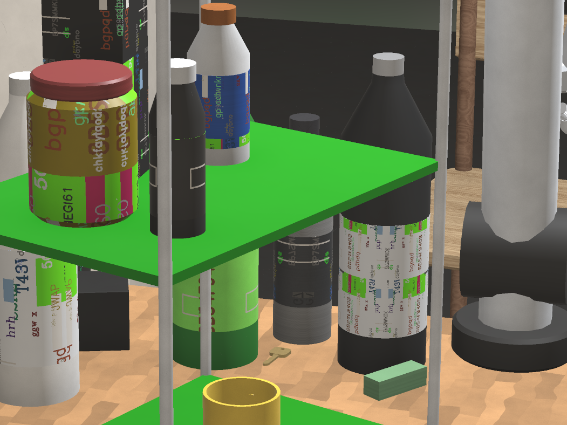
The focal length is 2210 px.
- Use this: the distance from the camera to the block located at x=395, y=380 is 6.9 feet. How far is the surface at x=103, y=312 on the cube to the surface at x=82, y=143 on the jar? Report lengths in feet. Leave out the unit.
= 1.7
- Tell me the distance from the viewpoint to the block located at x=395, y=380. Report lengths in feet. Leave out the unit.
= 6.9
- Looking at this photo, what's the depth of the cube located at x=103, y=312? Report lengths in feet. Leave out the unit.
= 7.2
